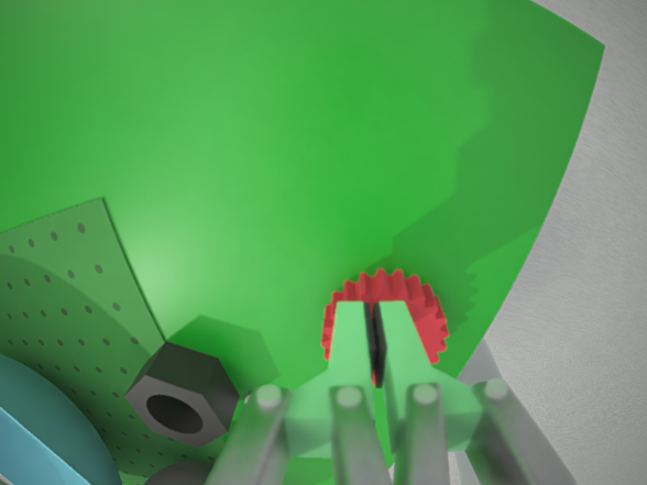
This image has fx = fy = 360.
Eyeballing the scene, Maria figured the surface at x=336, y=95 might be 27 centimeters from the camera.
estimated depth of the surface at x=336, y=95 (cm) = 9
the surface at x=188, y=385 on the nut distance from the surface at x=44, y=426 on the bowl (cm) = 8
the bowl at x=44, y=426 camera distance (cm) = 11
